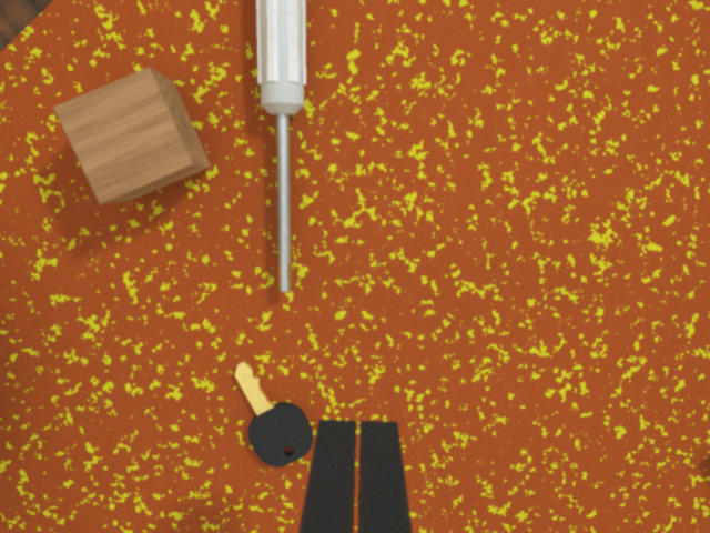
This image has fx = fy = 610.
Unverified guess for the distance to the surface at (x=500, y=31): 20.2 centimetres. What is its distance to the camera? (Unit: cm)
Its depth is about 21.8 centimetres.
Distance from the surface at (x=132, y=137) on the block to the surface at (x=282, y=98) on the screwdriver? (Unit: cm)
I'd say 5 centimetres.
